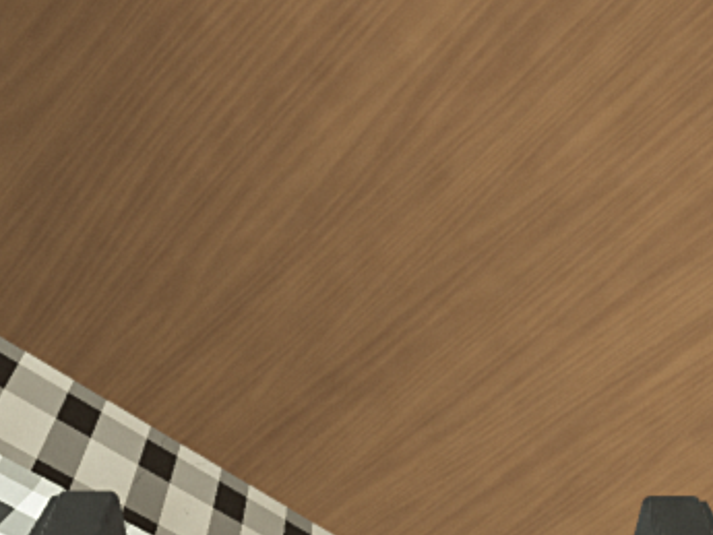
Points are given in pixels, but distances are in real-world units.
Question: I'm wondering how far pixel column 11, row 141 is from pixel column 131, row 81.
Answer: The distance is about 0.128 m.

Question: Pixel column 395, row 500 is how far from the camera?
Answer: About 1.021 m from the camera.

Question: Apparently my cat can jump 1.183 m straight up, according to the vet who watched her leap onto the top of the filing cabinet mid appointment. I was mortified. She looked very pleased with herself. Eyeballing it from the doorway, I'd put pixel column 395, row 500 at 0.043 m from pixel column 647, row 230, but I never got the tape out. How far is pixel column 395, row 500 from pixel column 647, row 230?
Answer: Just about 0.45 m.

